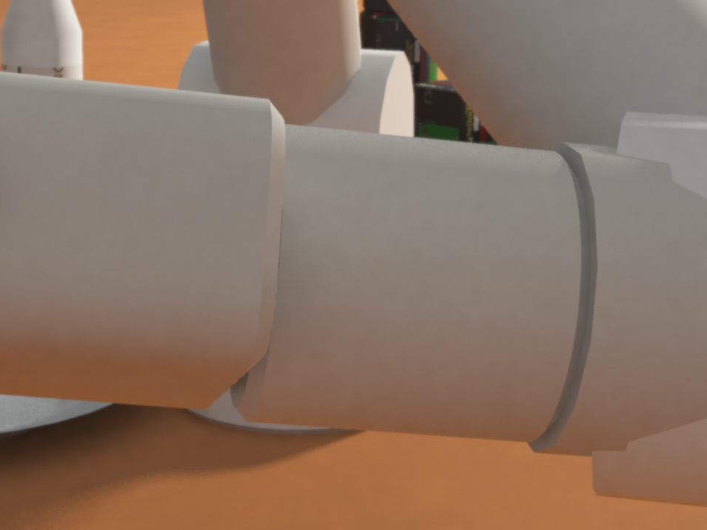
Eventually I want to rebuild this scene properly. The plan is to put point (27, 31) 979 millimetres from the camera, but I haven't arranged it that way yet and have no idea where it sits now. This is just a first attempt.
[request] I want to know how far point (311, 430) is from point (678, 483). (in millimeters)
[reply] approx 466 millimetres
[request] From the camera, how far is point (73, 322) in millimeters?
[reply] I'd estimate 337 millimetres.
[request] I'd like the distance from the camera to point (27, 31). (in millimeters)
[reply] It's 1268 millimetres away.
